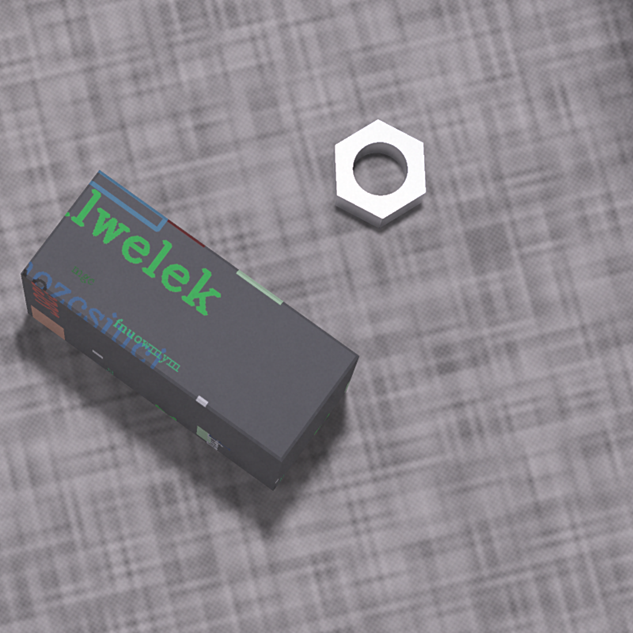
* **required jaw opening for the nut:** 3 cm.
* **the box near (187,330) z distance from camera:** 85 cm.
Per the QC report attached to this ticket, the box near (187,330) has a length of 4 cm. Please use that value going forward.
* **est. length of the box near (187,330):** 4 cm.
